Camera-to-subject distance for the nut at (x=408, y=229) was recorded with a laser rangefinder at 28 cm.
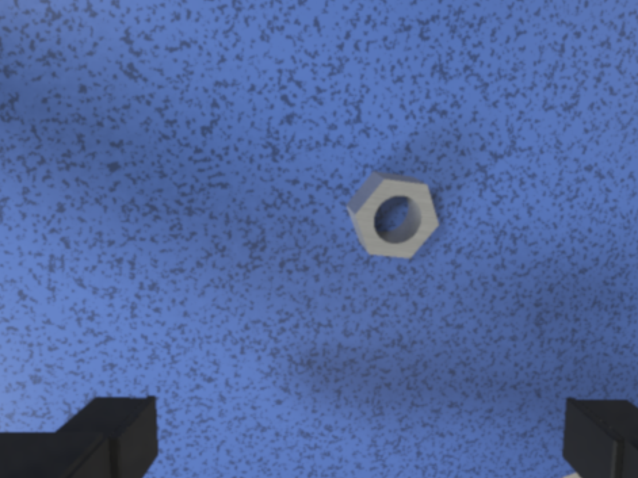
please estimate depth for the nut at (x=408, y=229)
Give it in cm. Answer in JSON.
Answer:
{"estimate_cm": 28}
